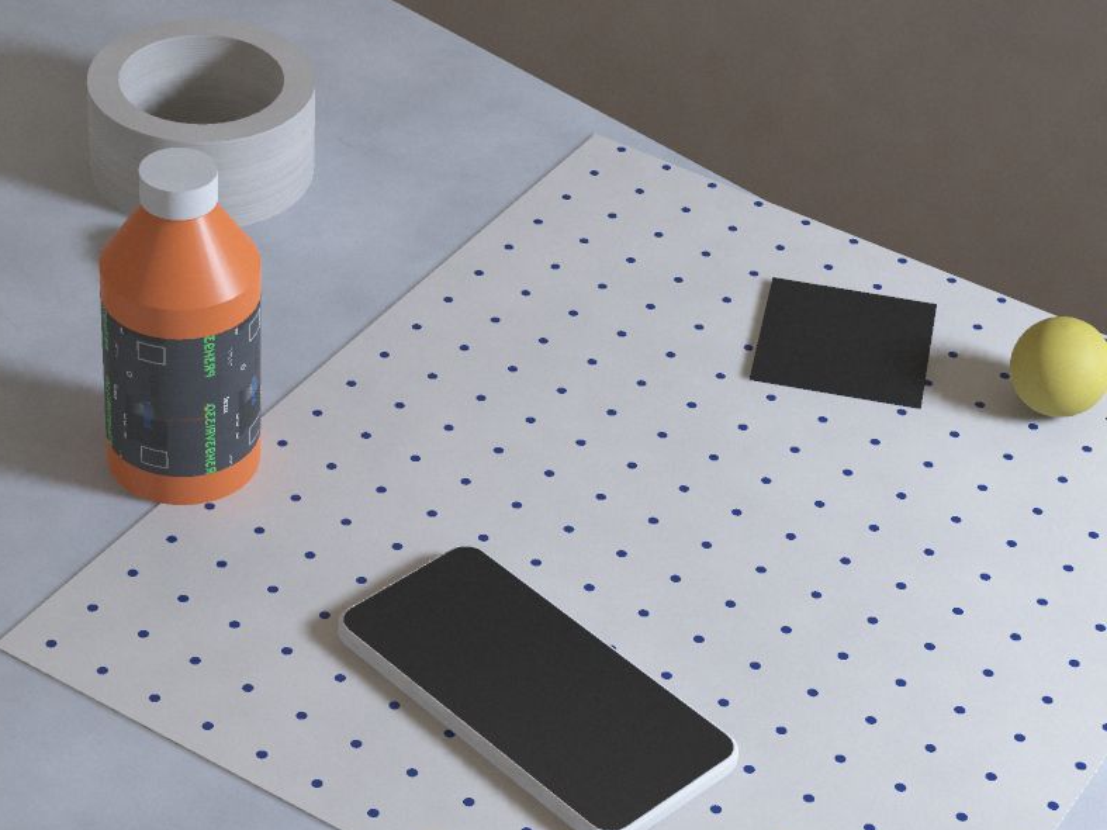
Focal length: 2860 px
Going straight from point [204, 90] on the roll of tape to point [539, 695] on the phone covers 16.6 in.
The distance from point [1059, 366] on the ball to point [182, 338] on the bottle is 14.6 in.
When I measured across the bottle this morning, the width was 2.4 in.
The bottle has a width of 2.4 in.
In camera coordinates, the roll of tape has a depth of 52.8 in.
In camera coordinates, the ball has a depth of 46.4 in.
